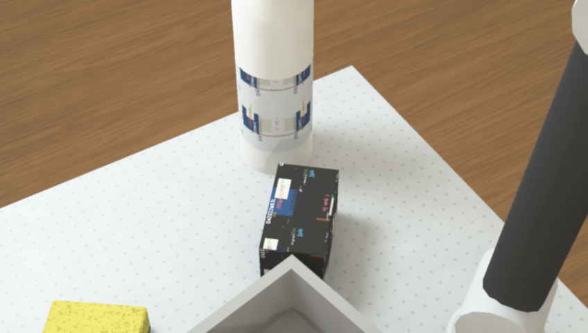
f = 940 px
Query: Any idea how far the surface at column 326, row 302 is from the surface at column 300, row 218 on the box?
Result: approx. 4.3 inches
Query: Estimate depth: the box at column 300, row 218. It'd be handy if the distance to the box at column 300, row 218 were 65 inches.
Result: approx. 39.4 inches
